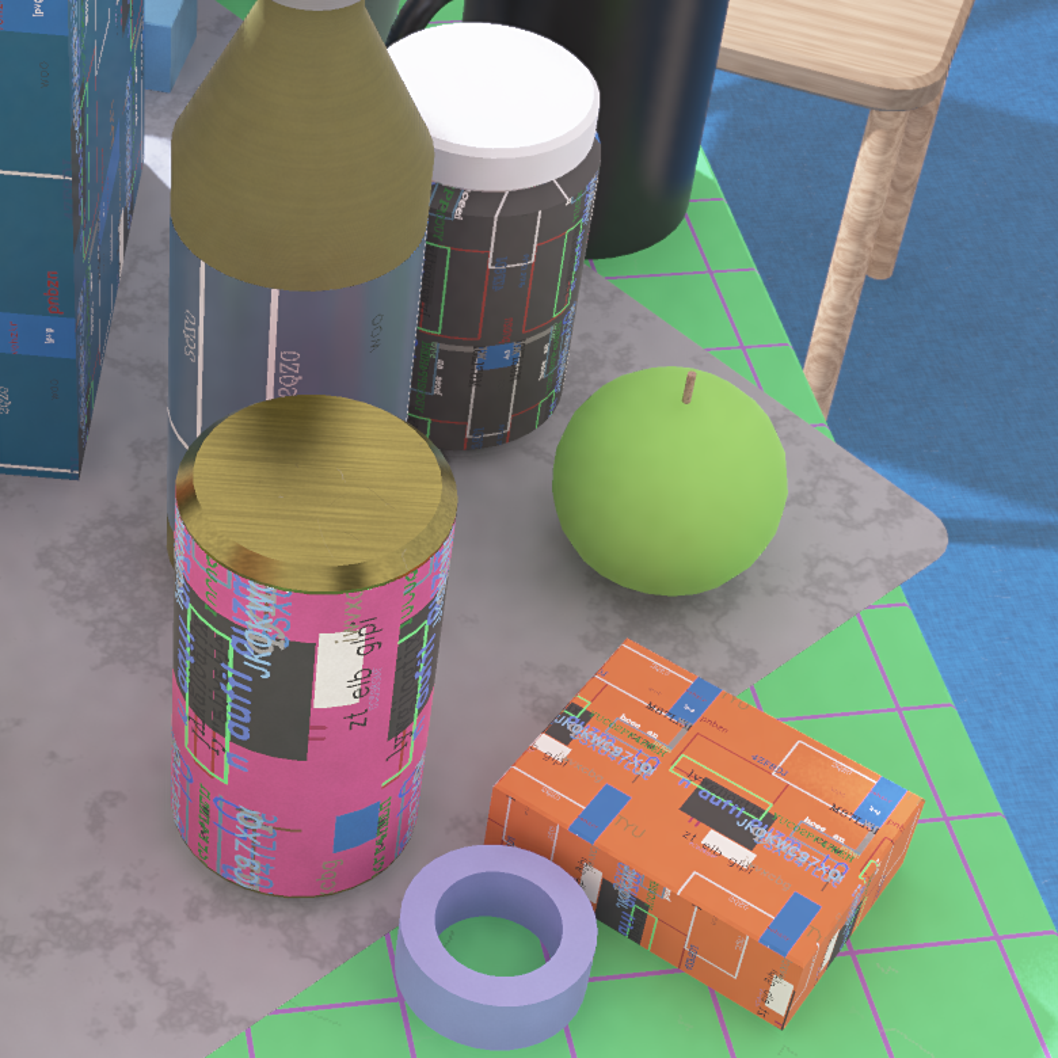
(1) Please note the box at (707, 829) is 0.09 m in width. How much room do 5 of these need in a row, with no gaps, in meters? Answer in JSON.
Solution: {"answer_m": 0.45}
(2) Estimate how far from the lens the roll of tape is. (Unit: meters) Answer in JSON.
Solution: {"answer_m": 0.57}
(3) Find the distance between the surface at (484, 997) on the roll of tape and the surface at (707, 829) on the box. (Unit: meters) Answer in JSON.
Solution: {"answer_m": 0.07}
